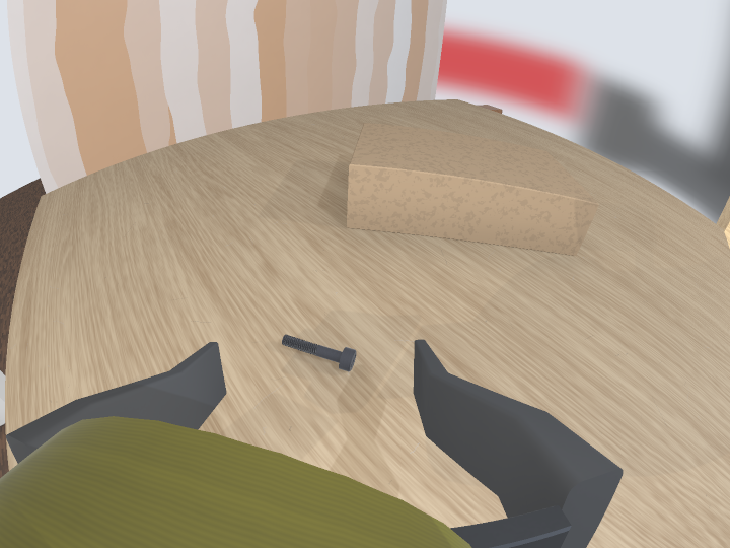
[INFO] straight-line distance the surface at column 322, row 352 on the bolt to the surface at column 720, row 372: 30.7 centimeters
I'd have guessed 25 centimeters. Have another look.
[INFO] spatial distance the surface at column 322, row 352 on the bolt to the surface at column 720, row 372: 30.7 centimeters
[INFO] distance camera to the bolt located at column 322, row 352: 16 centimeters
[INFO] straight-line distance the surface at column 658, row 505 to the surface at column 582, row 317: 13.6 centimeters
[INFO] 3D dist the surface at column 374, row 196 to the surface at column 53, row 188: 52.6 centimeters
